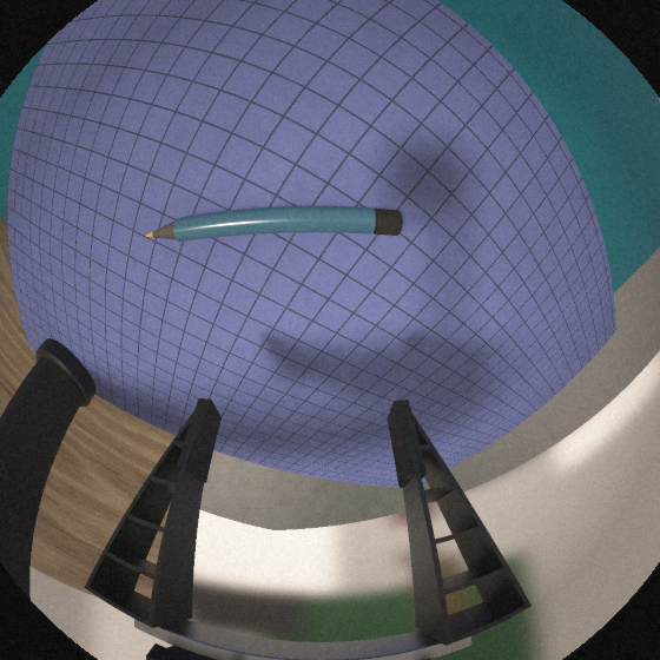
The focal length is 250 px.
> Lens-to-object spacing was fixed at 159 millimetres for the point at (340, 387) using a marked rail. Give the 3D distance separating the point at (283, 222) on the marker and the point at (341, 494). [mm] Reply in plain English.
Measured point to point, the point at (283, 222) on the marker and the point at (341, 494) are 2473 millimetres apart.
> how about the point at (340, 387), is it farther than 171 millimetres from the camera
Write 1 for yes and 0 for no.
0
